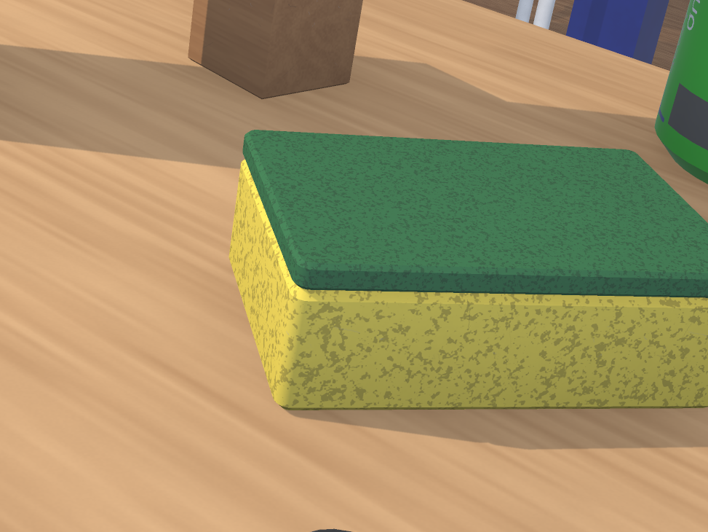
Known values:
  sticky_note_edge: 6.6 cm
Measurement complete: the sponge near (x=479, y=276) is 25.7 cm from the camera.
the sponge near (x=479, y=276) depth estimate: 25.7 cm
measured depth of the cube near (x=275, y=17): 40.5 cm
